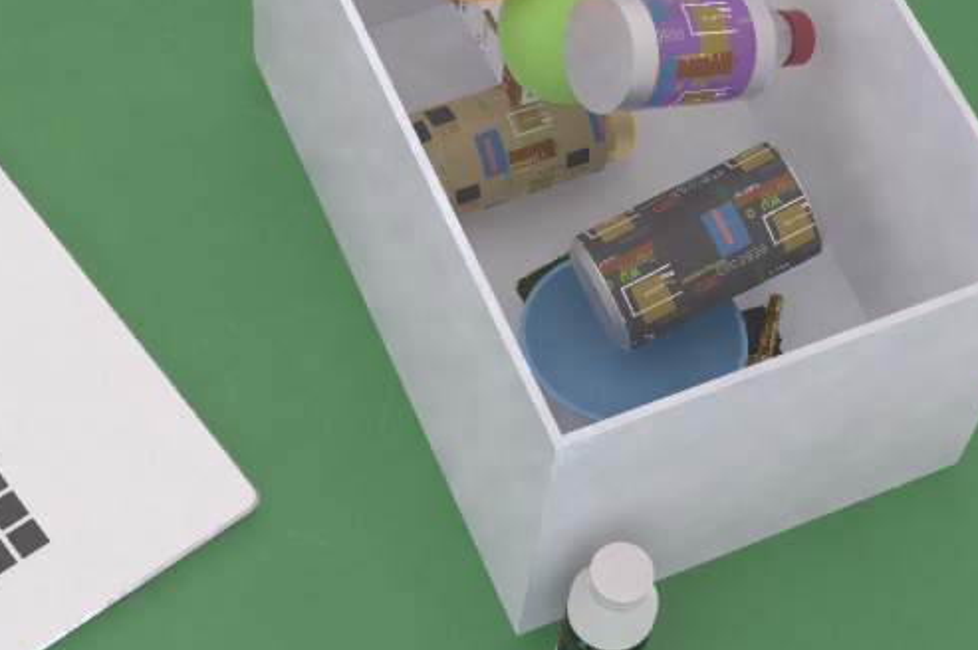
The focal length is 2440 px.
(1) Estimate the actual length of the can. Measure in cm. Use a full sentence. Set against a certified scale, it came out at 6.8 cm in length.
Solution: The true length of the can, not its pixel size, is 6.8 cm.
